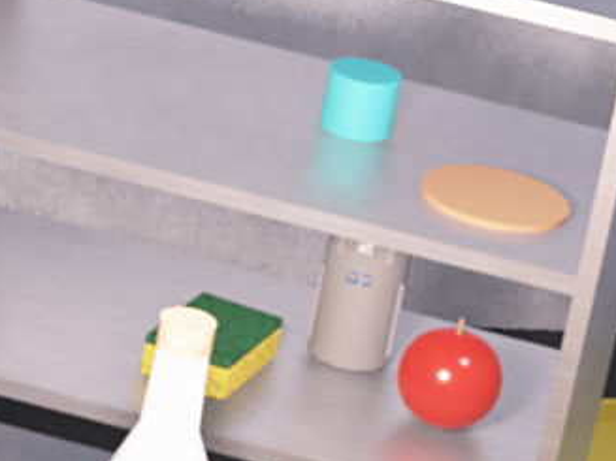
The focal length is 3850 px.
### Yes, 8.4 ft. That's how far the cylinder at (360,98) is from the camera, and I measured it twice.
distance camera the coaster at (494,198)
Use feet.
8.2 ft from the camera.

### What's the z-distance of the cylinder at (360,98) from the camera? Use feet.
The depth is 8.4 ft.

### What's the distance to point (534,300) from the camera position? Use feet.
It's 10.6 ft away.

